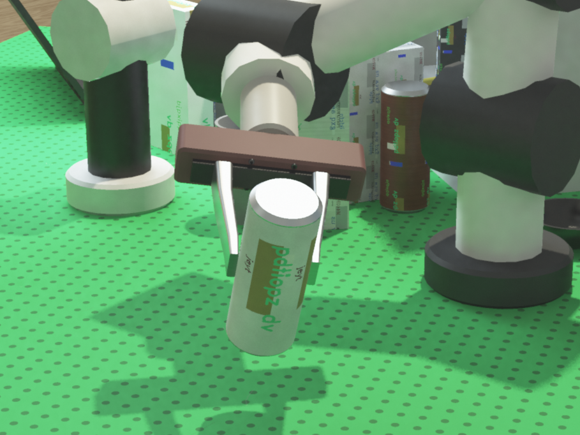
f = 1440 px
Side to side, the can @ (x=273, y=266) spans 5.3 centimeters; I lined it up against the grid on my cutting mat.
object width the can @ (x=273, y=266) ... 5.3 centimeters.
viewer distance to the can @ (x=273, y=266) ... 105.2 centimeters.
